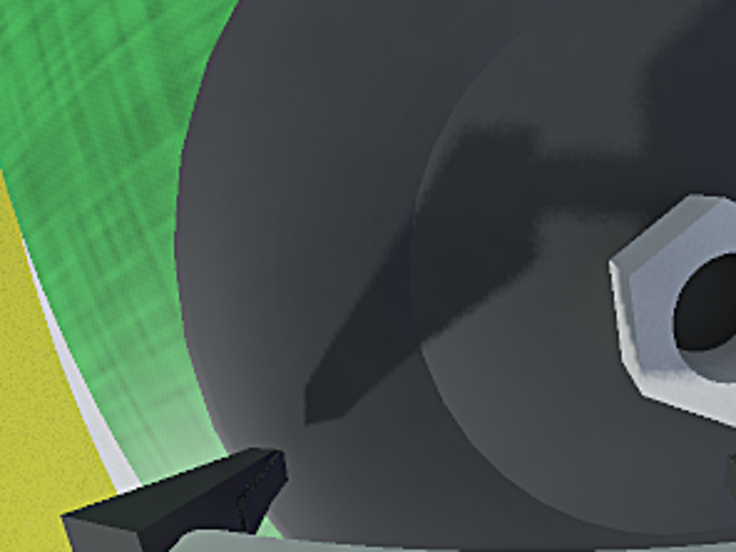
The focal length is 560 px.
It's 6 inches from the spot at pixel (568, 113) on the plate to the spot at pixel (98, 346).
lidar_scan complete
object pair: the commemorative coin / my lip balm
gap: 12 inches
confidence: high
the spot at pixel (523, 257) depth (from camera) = 5 inches
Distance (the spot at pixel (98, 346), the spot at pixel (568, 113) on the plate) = 6 inches
